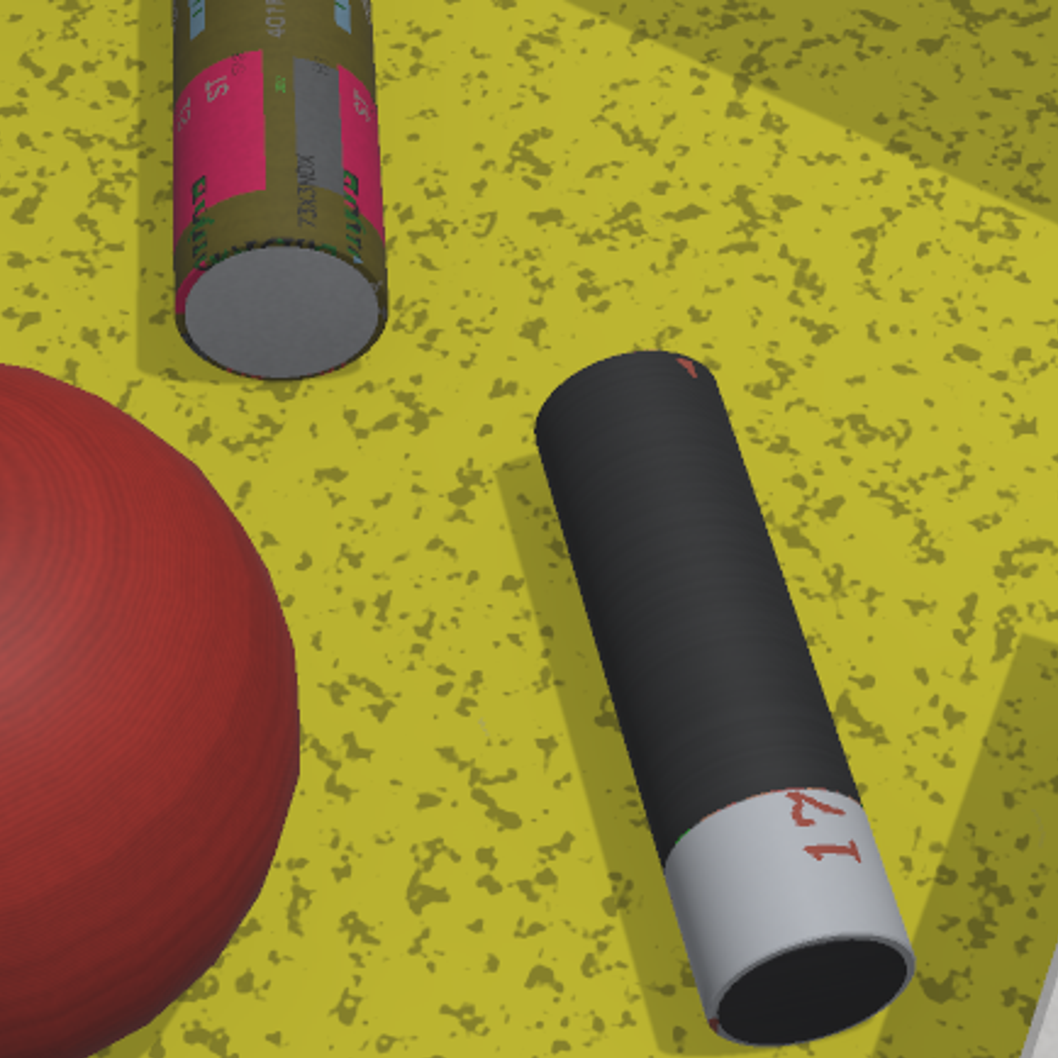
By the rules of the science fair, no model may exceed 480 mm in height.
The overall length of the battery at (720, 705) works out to 67 mm.
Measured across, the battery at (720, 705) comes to 18 mm.
